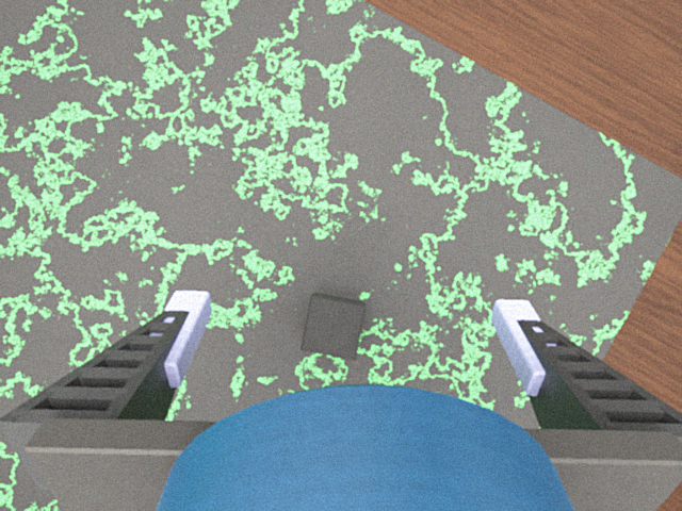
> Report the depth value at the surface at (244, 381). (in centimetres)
32.3 centimetres.
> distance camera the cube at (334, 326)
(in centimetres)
28.5 centimetres.
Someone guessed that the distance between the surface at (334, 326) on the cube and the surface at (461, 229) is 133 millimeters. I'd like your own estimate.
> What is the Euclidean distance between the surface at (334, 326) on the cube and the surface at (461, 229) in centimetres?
13.1 centimetres.
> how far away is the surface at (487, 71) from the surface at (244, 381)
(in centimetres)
32 centimetres.
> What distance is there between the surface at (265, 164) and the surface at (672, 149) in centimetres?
125.9 centimetres.
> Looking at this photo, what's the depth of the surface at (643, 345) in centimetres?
108.2 centimetres.
